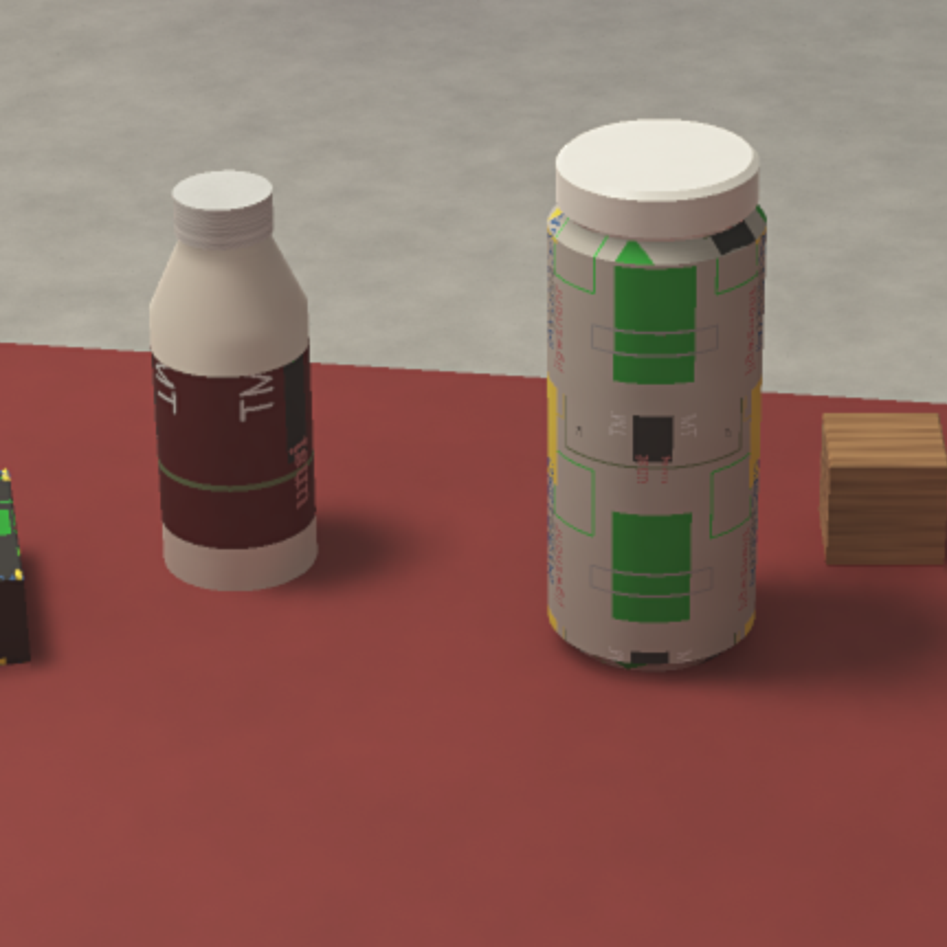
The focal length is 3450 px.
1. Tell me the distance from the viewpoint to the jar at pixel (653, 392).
Roughly 96.7 cm.
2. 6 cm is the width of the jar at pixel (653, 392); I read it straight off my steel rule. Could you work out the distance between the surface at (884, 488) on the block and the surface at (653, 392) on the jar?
12 cm
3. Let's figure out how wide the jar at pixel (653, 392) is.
You said it's 6 cm.
